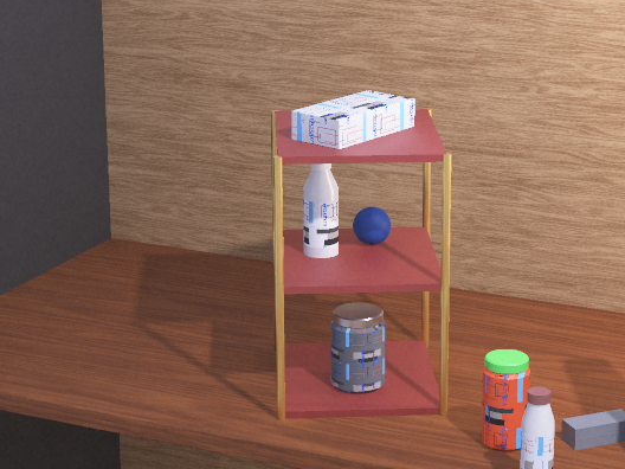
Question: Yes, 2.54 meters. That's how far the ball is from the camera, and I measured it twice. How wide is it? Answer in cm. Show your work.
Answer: Distance from the camera = 254.0 cm (from the question)
Edge pixels: (358, 239), (385, 212)
Apparent size = √((385 - 358)² + (239 - 212)²) = 38 px
Focal length ≈ 1720 px
True size = distance from the camera · apparent size / focal length = 254.0 · 38 / 1720 = 5.6 cm
